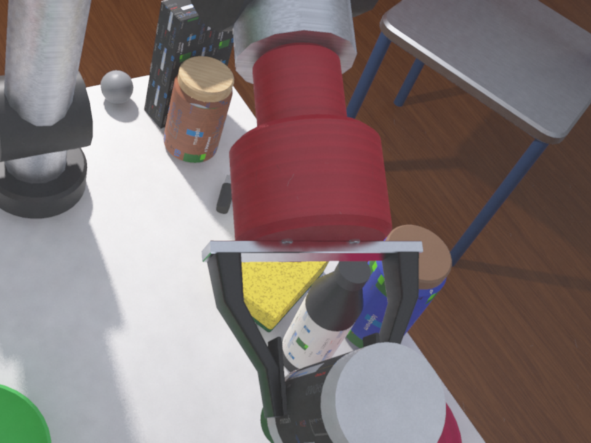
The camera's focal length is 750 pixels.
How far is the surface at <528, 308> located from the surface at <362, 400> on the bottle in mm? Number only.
1594
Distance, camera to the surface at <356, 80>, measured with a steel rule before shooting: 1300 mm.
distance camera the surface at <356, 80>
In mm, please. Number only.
1300
